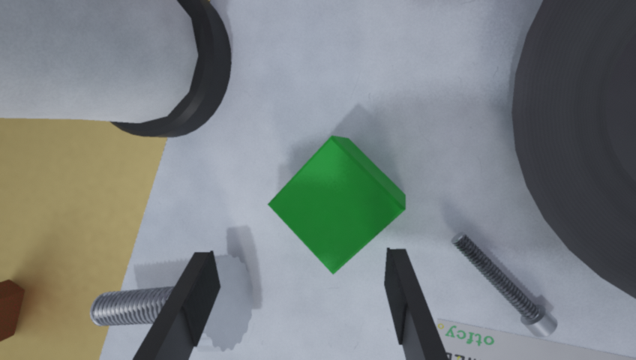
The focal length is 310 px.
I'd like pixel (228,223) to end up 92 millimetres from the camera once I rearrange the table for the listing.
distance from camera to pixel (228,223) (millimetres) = 191
